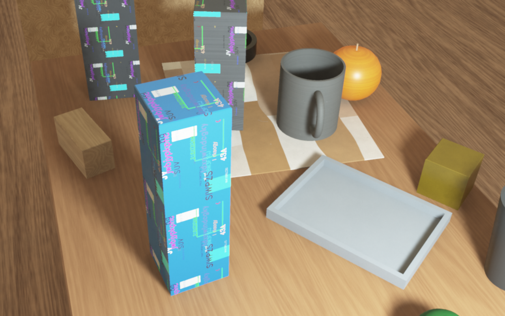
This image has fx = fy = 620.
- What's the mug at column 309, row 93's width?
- 83 millimetres
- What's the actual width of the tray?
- 177 millimetres
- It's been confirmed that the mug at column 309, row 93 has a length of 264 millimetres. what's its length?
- 264 millimetres
